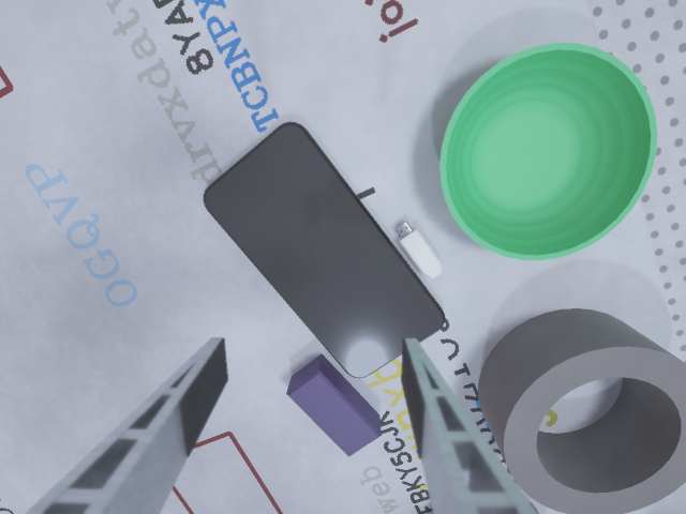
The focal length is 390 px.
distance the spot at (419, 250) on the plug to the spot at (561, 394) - 0.107 m
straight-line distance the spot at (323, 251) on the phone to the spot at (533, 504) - 0.241 m
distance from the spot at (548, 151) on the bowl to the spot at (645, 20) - 0.799 m
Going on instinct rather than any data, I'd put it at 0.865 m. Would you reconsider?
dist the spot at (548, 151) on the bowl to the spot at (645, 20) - 0.799 m
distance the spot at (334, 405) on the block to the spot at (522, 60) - 0.214 m
